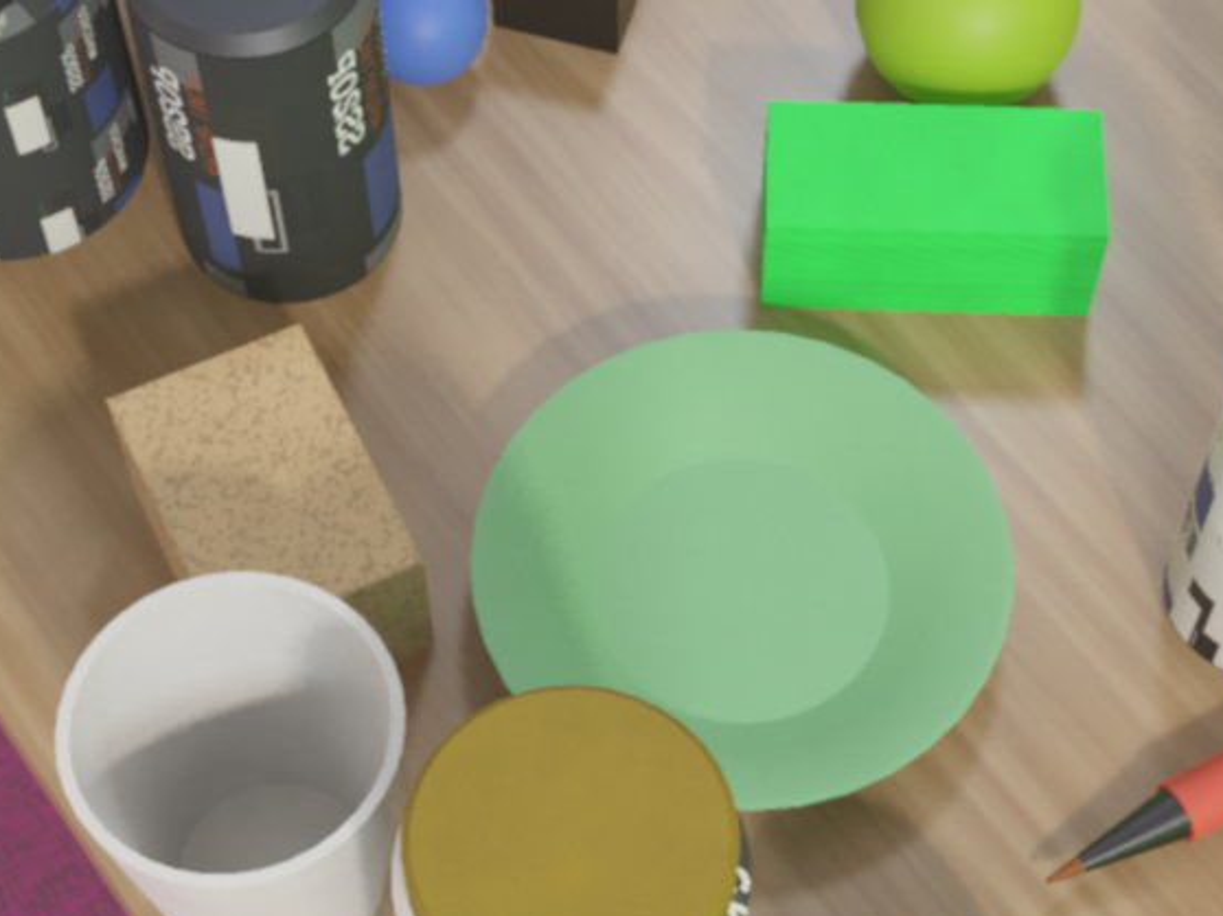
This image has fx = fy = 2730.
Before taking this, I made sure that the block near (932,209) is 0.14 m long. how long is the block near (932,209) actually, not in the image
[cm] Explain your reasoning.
Actual size = 14.0 cm (given)
So the length is 14.0 cm.
